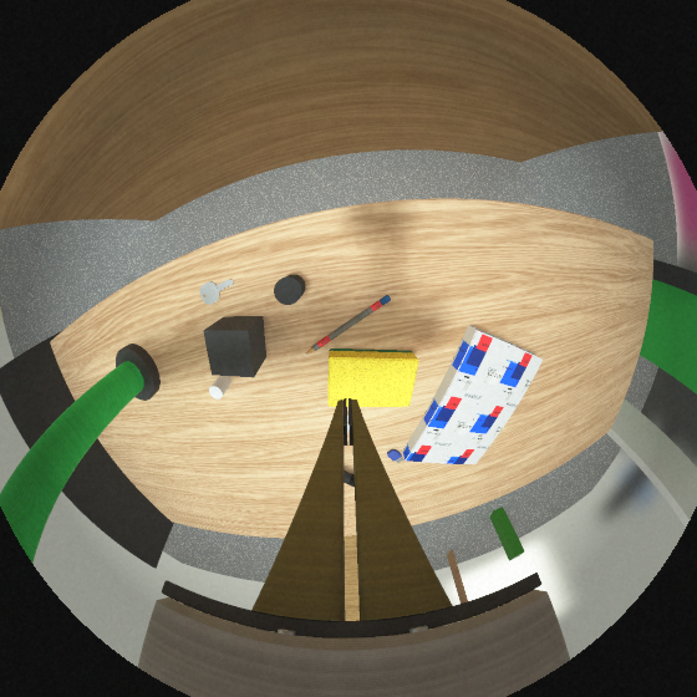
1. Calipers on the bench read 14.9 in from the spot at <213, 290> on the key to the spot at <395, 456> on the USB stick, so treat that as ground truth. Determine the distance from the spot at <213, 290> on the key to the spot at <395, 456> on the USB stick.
I'll go with the given 14.9 in.
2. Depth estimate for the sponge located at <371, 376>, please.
That's 11.3 in.
